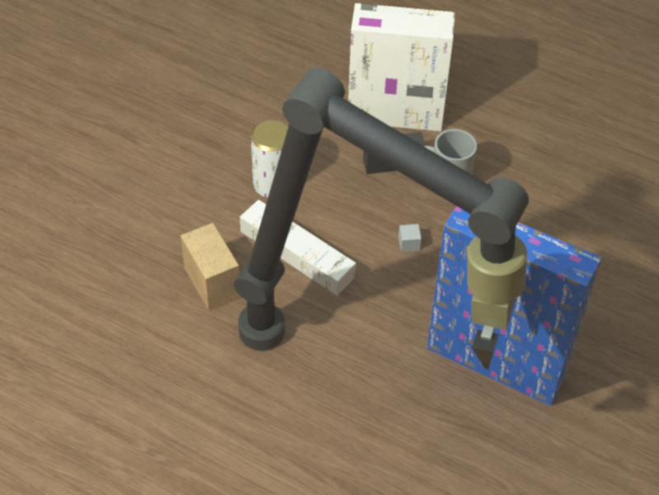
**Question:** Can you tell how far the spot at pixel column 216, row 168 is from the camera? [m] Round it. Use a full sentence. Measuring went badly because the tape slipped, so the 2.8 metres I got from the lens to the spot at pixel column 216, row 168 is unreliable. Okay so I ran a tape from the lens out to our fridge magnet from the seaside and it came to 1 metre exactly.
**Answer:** In camera coordinates, the spot at pixel column 216, row 168 has a depth of 2.1 metres.

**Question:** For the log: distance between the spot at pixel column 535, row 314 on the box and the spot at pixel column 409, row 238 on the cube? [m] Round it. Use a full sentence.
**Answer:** Taking depth into account, the spot at pixel column 535, row 314 on the box and the spot at pixel column 409, row 238 on the cube are 0.3 metres apart.

